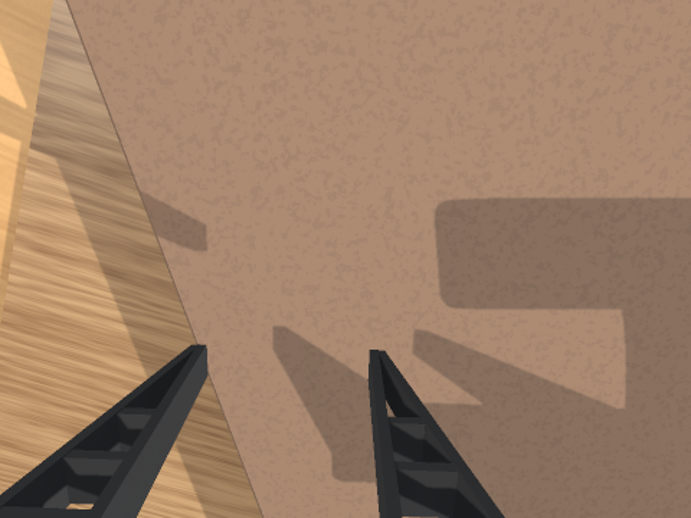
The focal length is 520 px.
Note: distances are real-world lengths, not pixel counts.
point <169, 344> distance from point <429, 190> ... 98 mm
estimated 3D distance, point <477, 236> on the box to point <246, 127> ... 61 mm
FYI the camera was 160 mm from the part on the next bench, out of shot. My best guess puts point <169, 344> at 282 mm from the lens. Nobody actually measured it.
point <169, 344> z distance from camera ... 166 mm
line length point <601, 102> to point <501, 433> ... 89 mm
